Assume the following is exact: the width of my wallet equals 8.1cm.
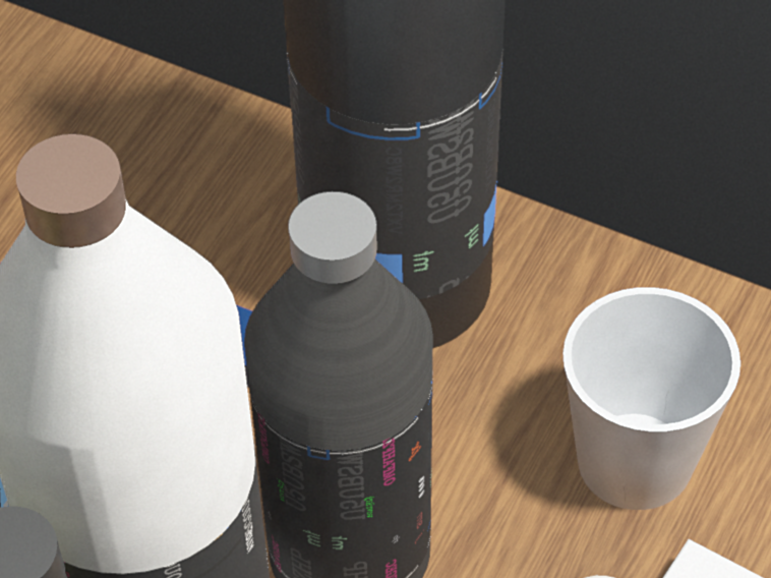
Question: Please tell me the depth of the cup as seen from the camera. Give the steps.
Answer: Real size ≈ 6.8 cm
Edges: (563, 358), (712, 431)
Apparent size = sqrt((712 - 563)^2 + (431 - 358)^2) = 166 px
Focal length ≈ 2090 px
Distance = focal length * real size / apparent size = 2090 * 6.8 / 166 = 85.6 cm
